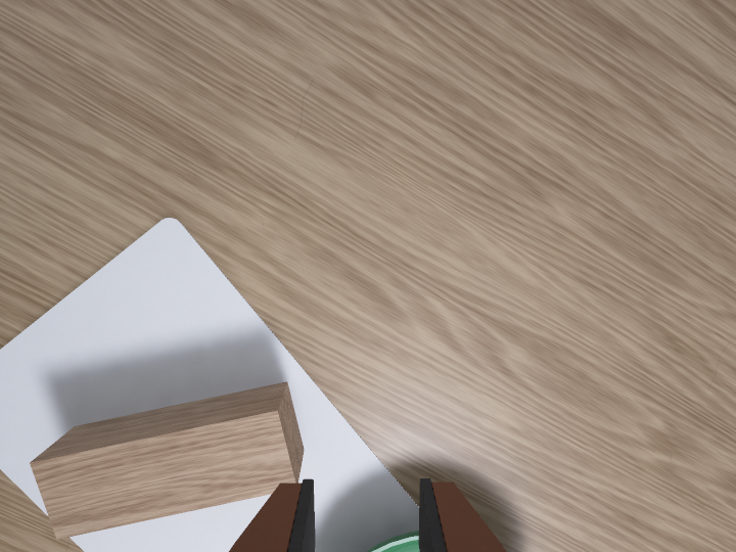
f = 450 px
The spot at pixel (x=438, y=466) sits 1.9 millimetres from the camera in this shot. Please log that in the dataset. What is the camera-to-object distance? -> About 350 millimetres, going by the photo. Is 1.9 millimetres a typo?
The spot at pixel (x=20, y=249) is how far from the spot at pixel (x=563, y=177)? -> about 380 millimetres
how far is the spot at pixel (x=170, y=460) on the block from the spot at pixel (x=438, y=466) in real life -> about 192 millimetres
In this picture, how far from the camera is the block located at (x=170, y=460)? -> about 288 millimetres
